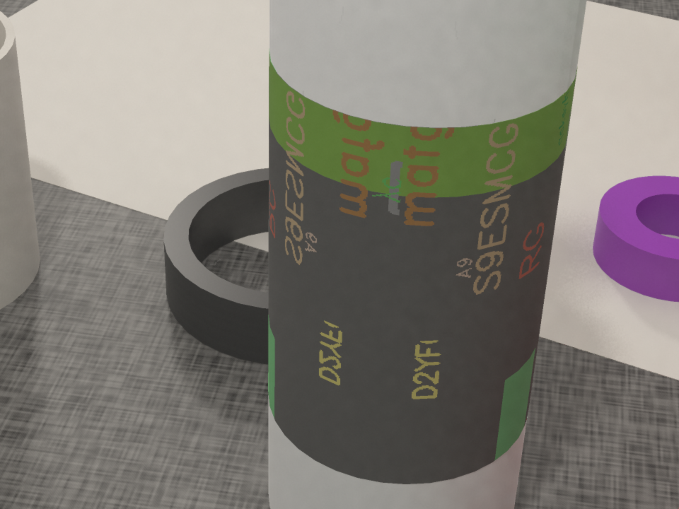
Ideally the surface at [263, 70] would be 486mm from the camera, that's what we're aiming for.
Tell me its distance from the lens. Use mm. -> 658mm
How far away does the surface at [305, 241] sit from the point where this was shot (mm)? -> 342mm
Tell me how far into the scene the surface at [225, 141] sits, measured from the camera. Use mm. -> 601mm
